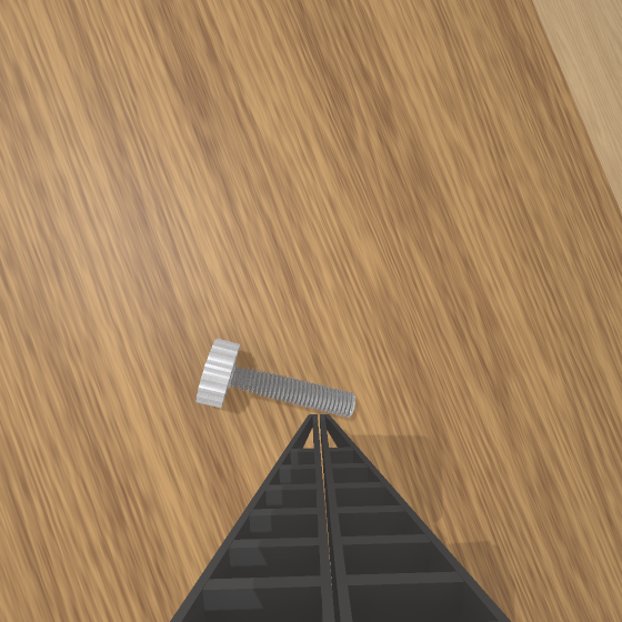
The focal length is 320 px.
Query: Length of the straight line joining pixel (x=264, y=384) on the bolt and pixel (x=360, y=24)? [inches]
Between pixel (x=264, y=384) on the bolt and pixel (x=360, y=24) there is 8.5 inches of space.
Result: 8.5 inches
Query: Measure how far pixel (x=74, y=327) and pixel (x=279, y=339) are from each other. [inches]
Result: 3.7 inches
